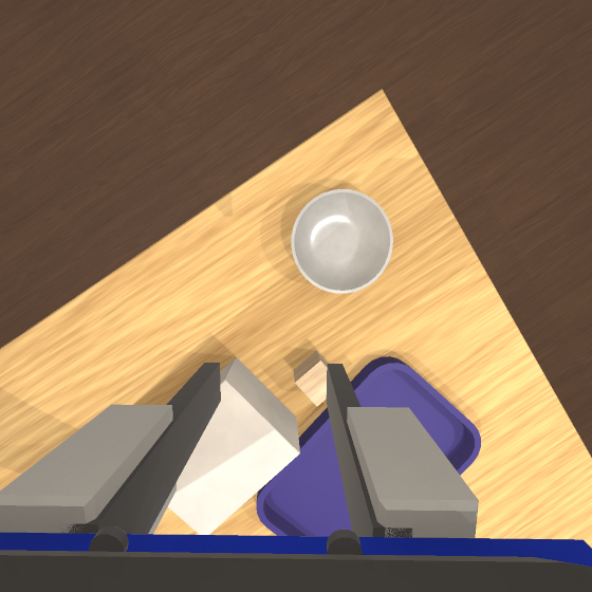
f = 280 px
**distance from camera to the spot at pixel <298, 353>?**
approximately 12.3 inches

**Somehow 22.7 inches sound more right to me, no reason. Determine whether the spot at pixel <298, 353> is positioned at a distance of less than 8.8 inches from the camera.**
no

